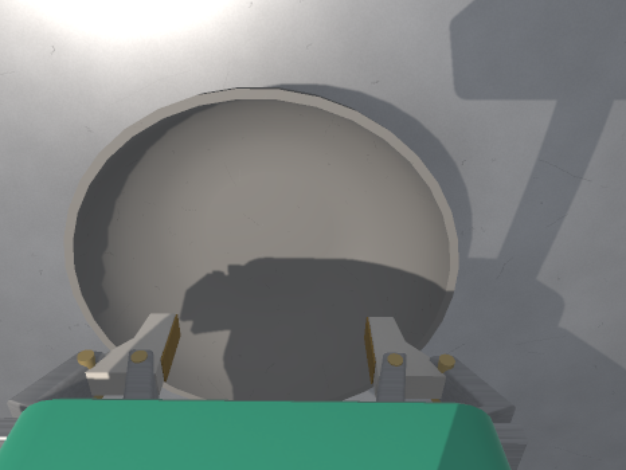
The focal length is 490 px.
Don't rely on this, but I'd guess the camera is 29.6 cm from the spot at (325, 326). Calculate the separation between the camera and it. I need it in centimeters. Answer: About 21.9 cm.
